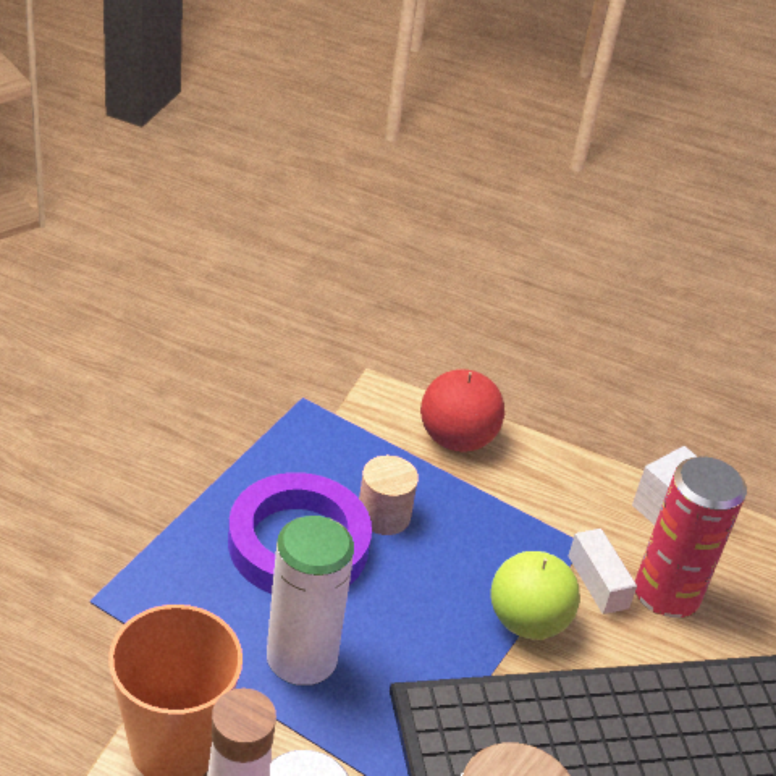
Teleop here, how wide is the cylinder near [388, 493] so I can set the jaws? 4.1 centimeters
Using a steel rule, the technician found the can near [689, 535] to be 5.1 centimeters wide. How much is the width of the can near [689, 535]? 5.1 centimeters
